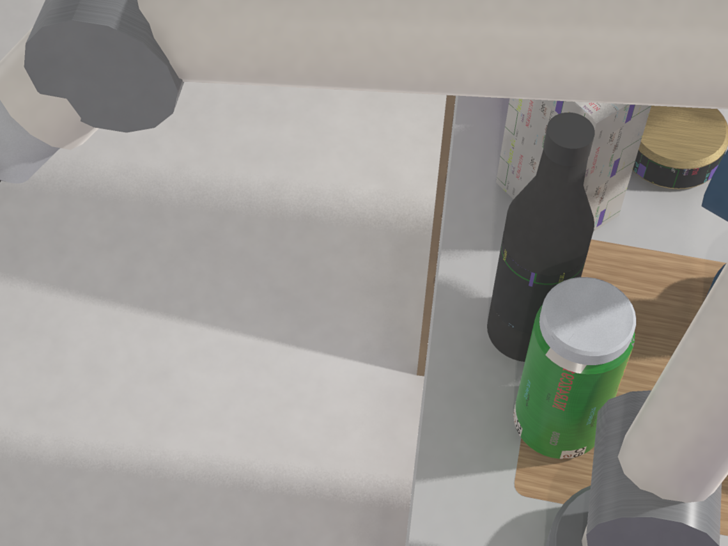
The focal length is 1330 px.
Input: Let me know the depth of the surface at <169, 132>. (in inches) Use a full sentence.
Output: Measured from the camera, the surface at <169, 132> is 90.2 inches away.
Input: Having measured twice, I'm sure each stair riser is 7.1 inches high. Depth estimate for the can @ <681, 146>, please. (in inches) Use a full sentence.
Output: The camera depth at the can @ <681, 146> is 42.8 inches.
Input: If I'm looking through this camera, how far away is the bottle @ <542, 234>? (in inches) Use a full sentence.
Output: The depth of the bottle @ <542, 234> is 34.9 inches.
